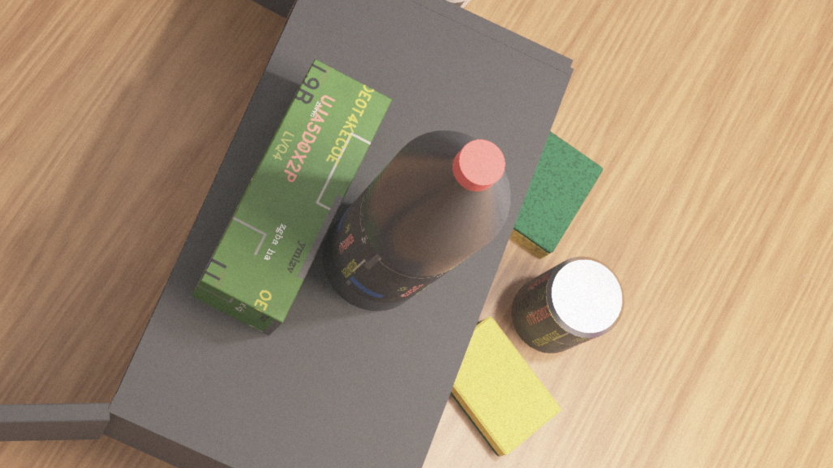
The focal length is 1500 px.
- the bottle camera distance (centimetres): 100.1
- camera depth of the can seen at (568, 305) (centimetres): 133.8
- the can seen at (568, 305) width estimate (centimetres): 7.2
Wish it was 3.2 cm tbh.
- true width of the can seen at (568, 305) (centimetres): 7.2
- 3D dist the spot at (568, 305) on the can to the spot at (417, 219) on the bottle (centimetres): 38.5
